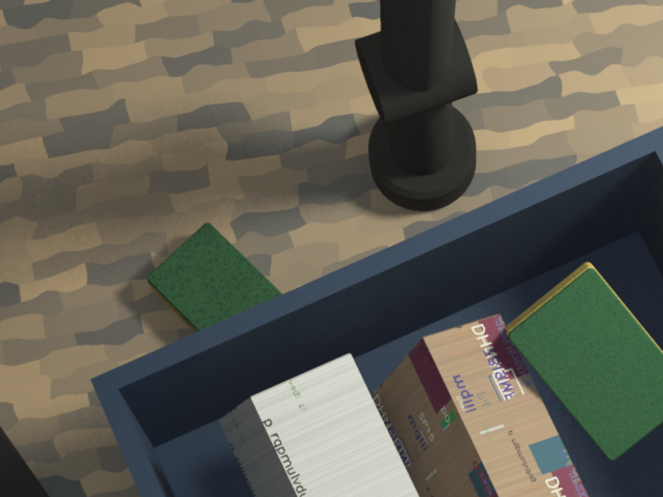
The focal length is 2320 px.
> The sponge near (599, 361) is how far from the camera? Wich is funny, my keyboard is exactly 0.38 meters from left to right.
1.46 meters
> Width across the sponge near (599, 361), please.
0.07 meters
